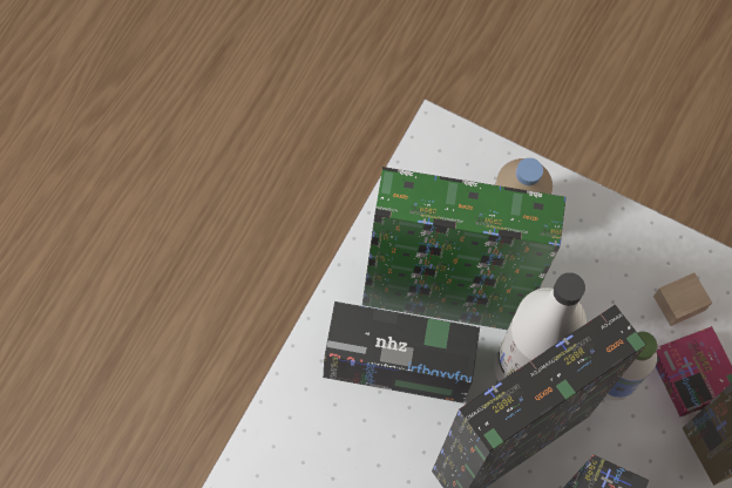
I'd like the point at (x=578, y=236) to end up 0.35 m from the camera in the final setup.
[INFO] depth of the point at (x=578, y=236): 1.79 m.
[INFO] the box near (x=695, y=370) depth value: 1.71 m.
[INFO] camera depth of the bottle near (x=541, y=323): 1.52 m.
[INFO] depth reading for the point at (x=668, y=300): 1.74 m.
